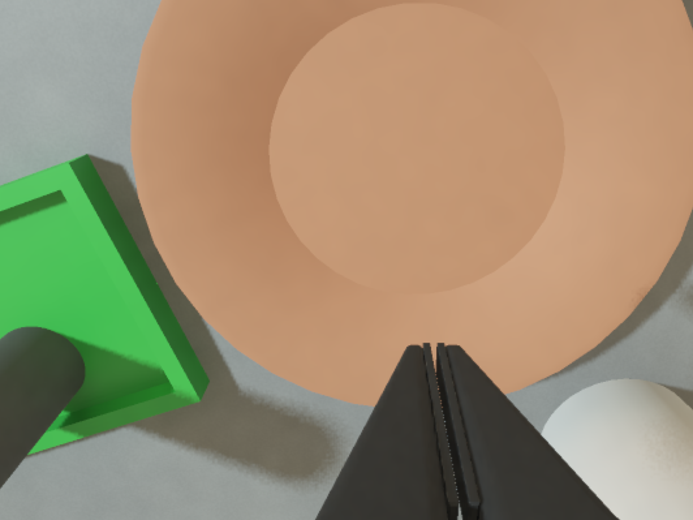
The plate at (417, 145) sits 0.157 m from the camera.
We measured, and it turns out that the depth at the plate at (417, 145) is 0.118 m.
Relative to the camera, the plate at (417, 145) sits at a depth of 0.118 m.
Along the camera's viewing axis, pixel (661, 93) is 0.104 m out.
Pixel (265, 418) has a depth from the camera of 0.149 m.
